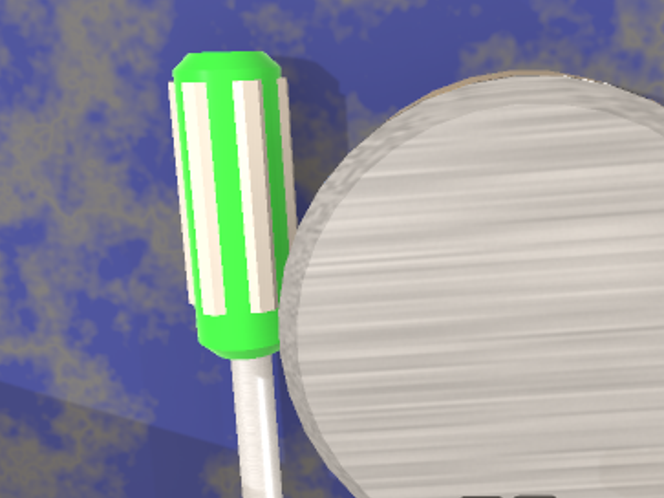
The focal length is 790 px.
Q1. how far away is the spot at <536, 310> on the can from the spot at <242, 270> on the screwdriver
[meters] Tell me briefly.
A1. About 0.054 m apart.

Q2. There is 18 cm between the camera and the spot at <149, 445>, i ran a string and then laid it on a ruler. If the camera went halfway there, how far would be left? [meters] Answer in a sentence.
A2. It works out to 0.09 m.

